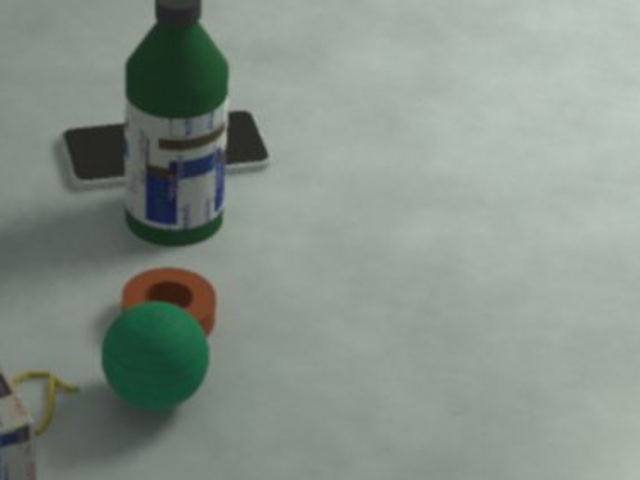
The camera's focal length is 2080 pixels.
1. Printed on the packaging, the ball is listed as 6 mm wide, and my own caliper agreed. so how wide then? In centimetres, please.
I think there's been a mix-up: it looks like 6 centimeters, not 6 mm.
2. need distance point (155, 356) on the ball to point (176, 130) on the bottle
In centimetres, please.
18 centimeters
